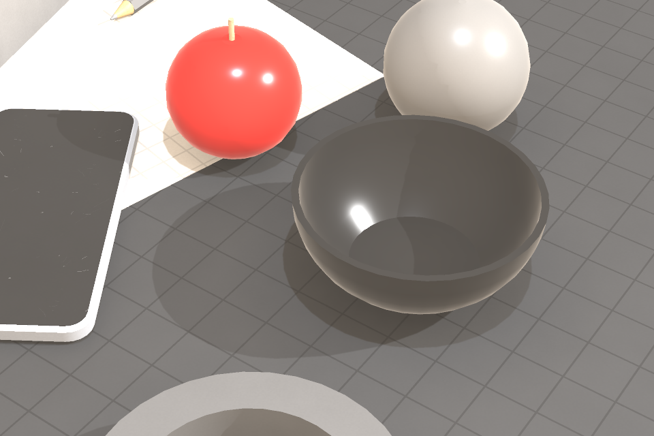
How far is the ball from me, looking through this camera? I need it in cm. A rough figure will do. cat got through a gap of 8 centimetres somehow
54 centimetres.
